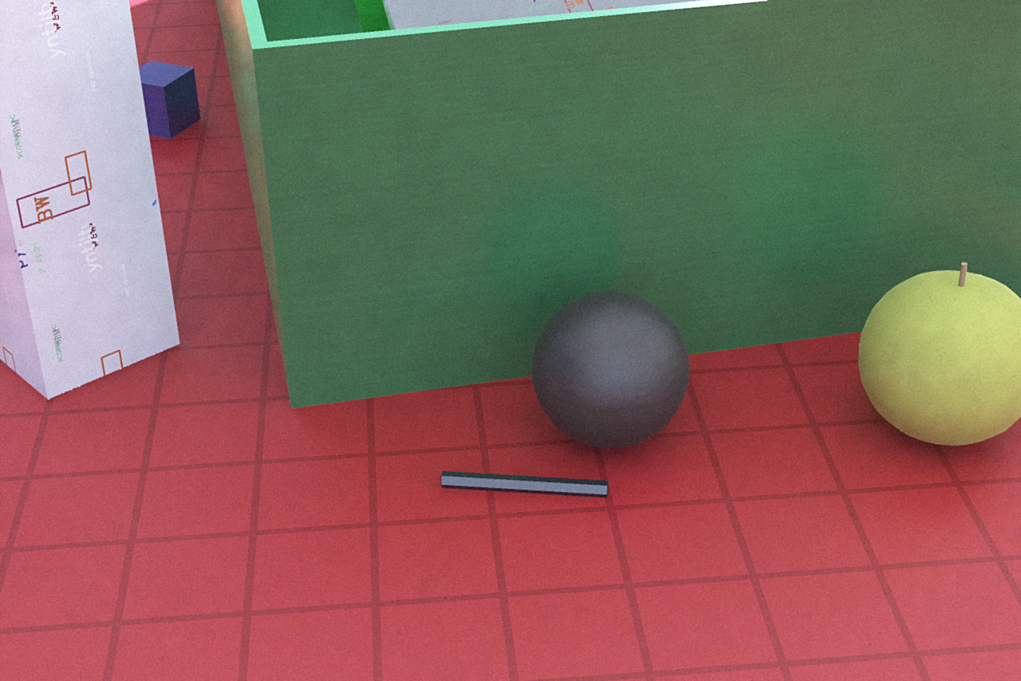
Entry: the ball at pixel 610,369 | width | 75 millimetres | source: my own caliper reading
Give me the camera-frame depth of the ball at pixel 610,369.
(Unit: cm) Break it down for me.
Real size: about 7.5 cm (given)
Opposite edges: (532, 369), (689, 369)
Size in the image = 689 - 532 = 157 px
Focal length: about 1590 px
Distance = focal length * real size / size in the image = 1590 * 7.5 / 157 = 76.0 cm
